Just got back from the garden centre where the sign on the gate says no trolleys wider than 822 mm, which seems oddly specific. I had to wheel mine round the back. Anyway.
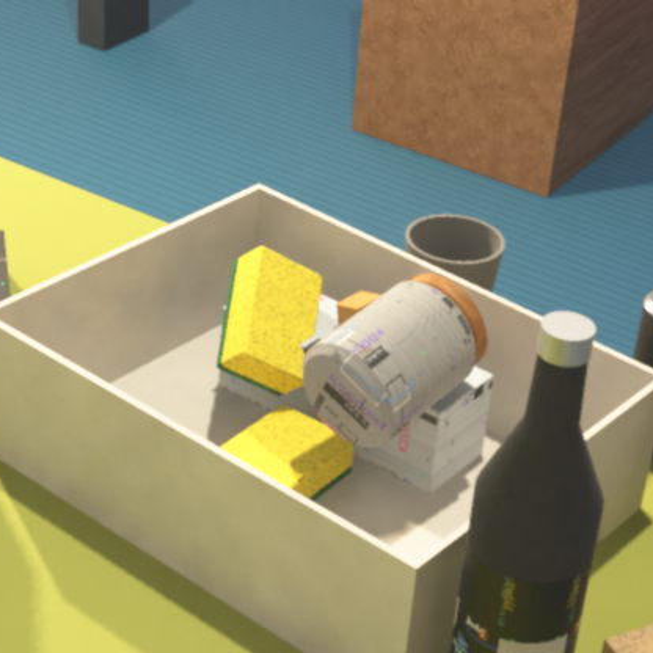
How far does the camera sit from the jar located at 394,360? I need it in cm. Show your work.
Physical span ≈ 13.7 cm
Opposite edges: (321, 416), (469, 298)
Apparent span = √((469 − 321)² + (416 − 298)²) = 189 px
Focal length ≈ 1710 px
Depth = focal length × physical span ÷ apparent span = 1710 × 13.7 ÷ 189 = 124.0 cm
